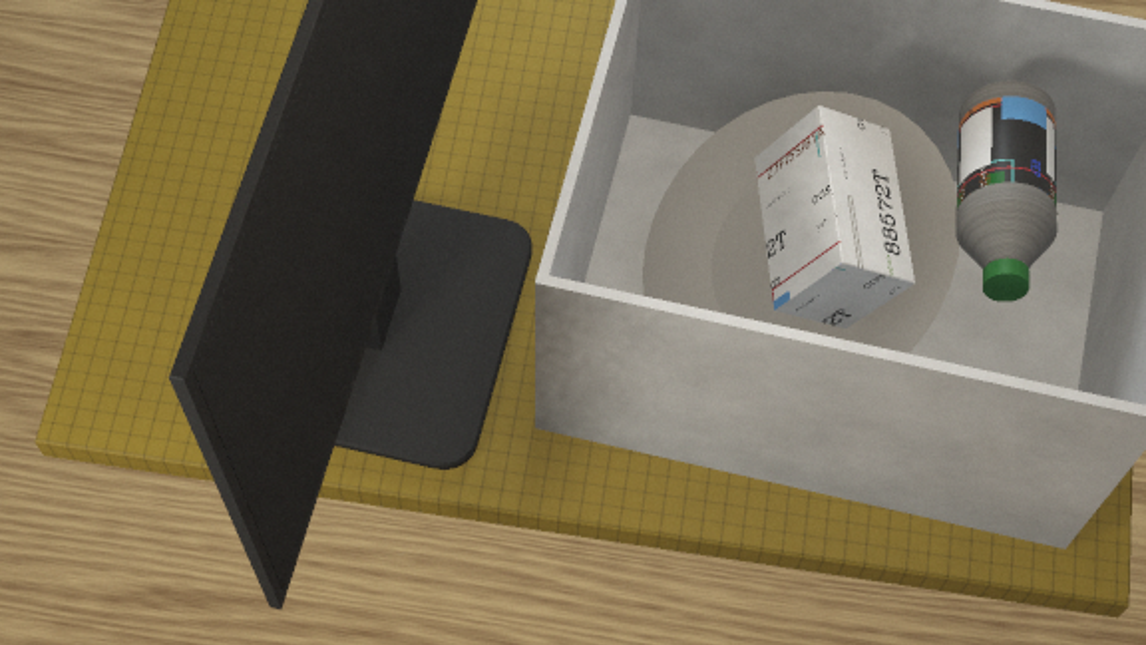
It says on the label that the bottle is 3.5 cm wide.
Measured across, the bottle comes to 3.5 cm.
